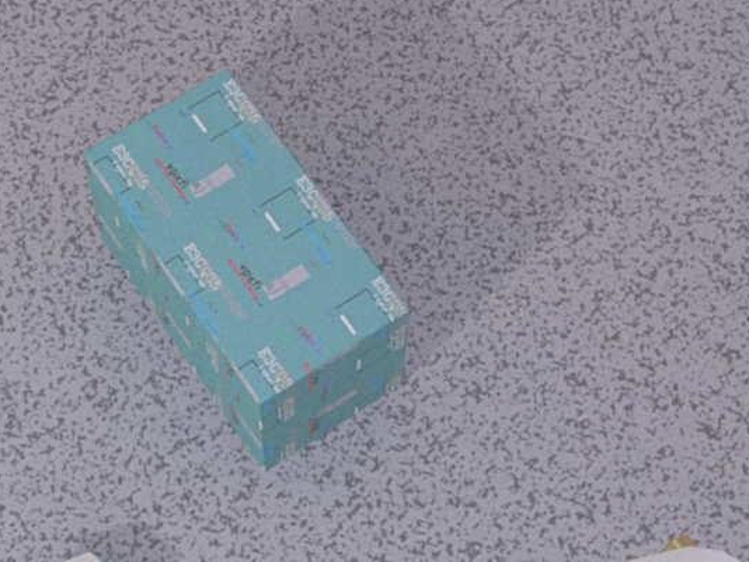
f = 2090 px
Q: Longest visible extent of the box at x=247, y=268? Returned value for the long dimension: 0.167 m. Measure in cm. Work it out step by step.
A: Physical span ≈ 16.7 cm (your figure)
Answer: 16.7 cm
